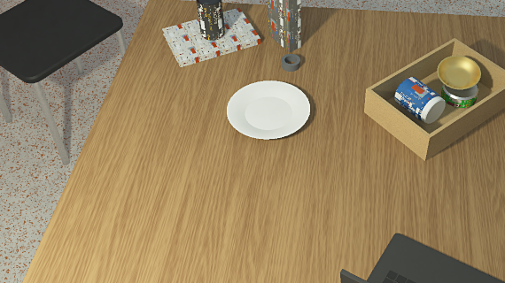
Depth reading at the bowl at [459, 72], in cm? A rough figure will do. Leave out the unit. 163
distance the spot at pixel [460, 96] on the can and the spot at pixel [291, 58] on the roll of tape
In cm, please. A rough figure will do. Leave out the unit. 44
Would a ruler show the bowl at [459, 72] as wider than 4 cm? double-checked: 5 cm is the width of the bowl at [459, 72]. yes
